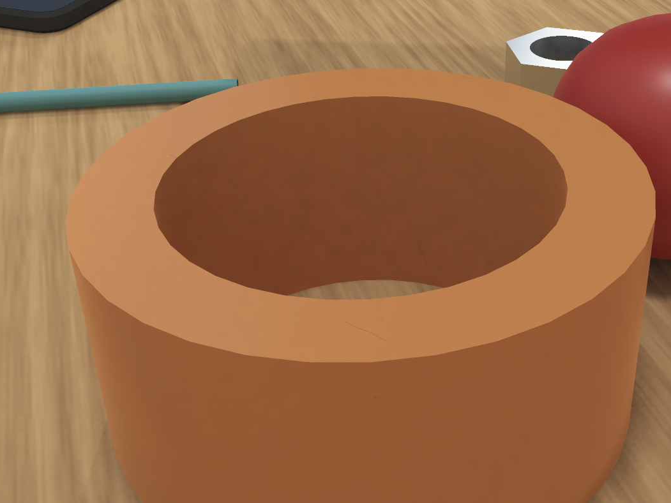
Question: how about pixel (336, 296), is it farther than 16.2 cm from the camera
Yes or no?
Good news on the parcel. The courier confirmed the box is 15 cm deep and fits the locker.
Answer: Yes.

